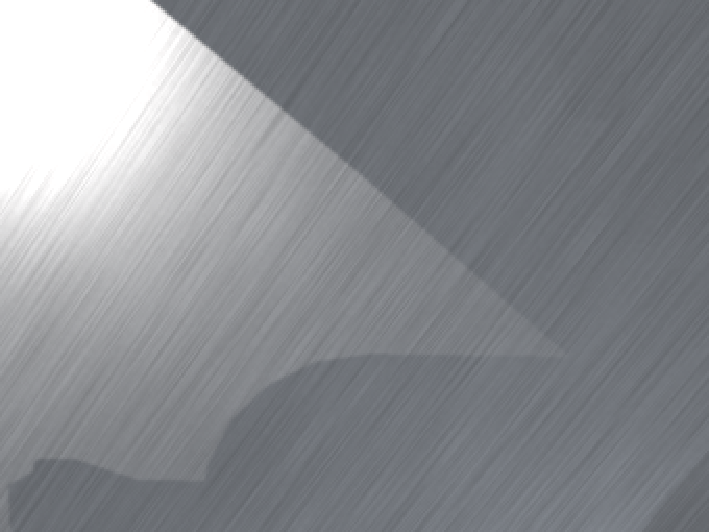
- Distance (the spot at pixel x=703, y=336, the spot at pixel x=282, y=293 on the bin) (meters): 0.06
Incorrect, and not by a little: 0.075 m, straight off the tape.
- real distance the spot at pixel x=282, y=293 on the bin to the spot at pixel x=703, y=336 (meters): 0.075
